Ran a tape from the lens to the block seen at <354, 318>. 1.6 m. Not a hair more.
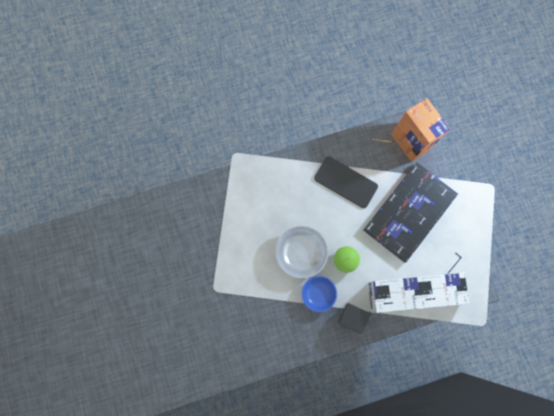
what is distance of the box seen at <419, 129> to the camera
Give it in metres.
1.55 m
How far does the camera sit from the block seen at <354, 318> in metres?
1.6 m
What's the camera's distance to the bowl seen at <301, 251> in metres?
1.68 m
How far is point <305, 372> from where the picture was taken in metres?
2.31 m
